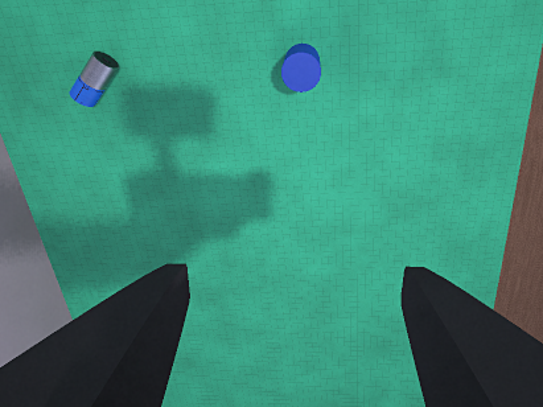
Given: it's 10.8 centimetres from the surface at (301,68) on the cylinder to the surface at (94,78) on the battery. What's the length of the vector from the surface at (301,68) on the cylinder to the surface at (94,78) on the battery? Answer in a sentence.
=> As the crow flies, the surface at (301,68) on the cylinder to the surface at (94,78) on the battery is 10.8 centimetres.
